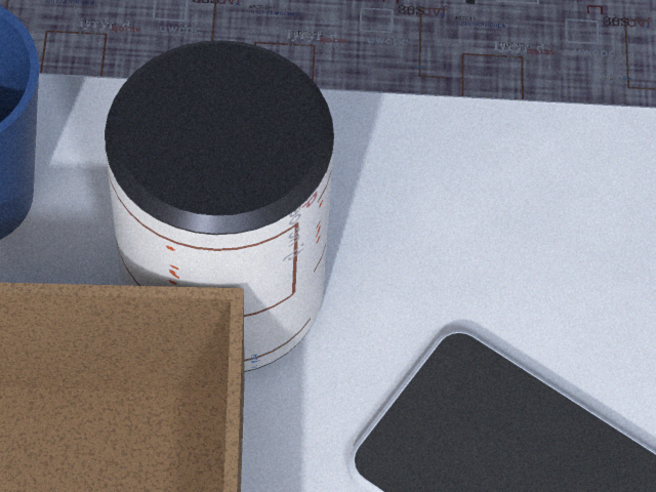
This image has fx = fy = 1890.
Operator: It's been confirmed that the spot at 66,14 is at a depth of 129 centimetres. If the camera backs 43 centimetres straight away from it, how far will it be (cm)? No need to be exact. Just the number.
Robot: 172
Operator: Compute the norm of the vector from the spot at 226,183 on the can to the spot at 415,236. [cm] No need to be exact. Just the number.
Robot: 11
